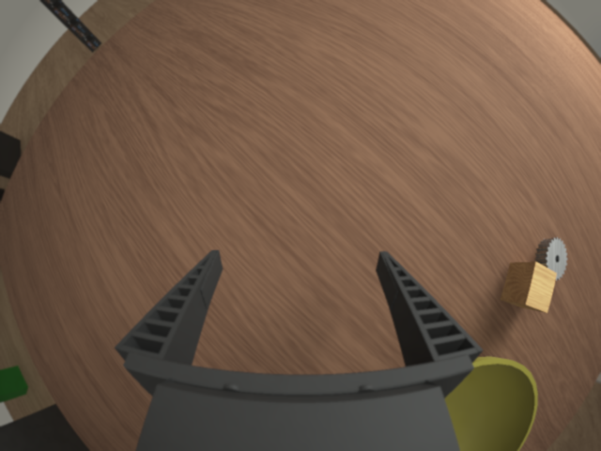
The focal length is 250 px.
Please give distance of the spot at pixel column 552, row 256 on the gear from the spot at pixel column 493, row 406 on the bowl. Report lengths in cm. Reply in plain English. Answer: That's roughly 11.8 centimeters.
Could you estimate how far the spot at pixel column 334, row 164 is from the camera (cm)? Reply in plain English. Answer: Approximately 15.3 centimeters.
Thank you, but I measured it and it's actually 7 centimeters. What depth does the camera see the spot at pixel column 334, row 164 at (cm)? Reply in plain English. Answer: 7 centimeters.
